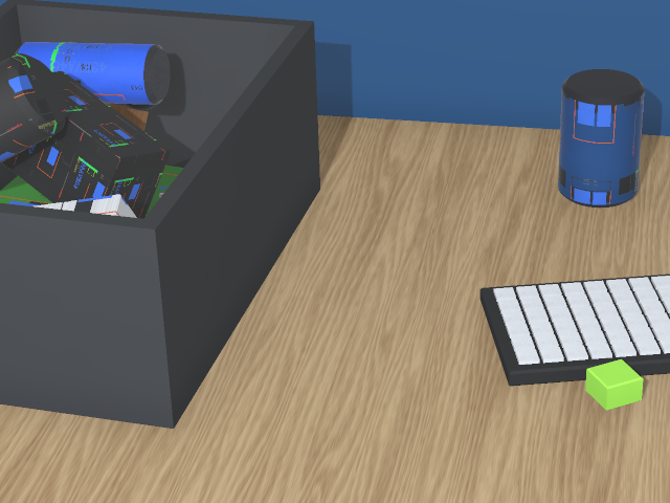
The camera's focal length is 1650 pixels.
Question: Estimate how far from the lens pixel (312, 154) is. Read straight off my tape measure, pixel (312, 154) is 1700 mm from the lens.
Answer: The depth is 1700 mm.

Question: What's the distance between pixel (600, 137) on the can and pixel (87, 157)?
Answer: 514 mm

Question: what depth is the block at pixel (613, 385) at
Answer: The camera is 1369 mm from the block at pixel (613, 385).

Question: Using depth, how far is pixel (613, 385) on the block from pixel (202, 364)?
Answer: I get 351 mm.

